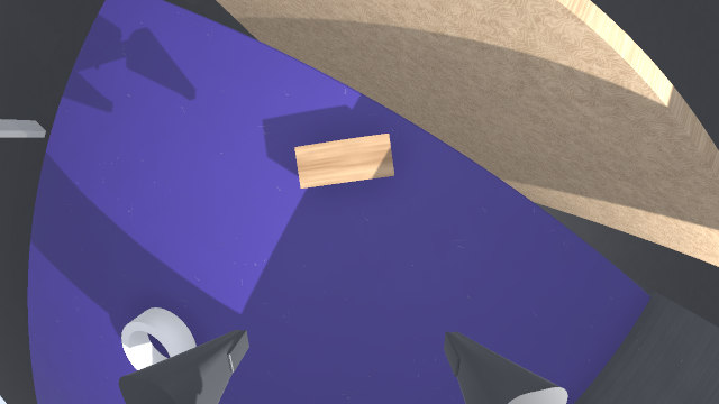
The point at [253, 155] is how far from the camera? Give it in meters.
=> 0.353
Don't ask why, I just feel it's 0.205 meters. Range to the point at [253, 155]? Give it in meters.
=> 0.353
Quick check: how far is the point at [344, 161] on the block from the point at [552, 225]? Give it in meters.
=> 0.259
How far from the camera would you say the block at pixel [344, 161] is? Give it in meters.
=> 0.301
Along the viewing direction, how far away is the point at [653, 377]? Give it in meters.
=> 0.278
